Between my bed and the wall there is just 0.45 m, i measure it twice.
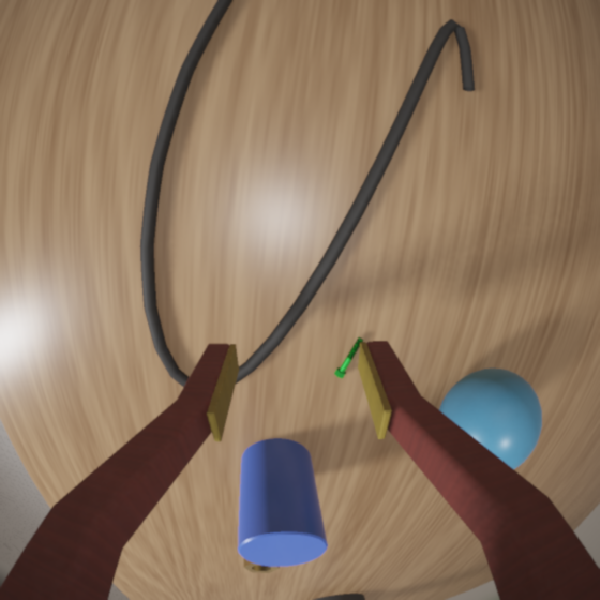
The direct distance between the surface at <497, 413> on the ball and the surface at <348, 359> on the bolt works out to 0.07 m.
